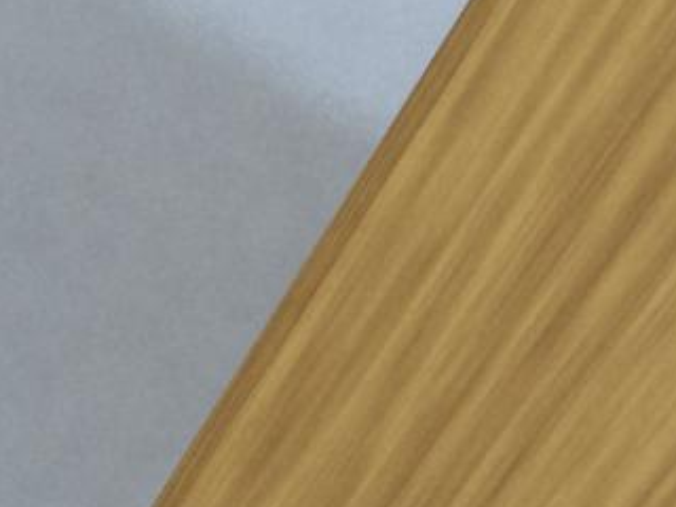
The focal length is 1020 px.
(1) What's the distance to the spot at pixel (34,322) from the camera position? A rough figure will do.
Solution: 115 cm
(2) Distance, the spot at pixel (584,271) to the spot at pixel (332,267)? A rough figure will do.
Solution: 5 cm
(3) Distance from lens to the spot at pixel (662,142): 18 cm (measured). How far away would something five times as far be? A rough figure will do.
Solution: 90 cm
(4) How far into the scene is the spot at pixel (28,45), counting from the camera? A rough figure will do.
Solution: 103 cm
